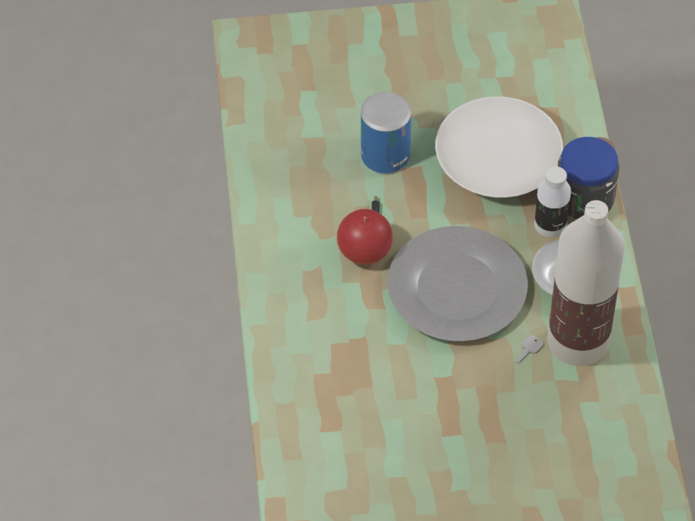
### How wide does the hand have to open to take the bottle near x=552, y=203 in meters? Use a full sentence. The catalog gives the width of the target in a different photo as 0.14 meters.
Edge to edge, the bottle near x=552, y=203 spans 0.05 meters.

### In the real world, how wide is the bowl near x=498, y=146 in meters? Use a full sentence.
The width of the bowl near x=498, y=146 is 0.19 meters.

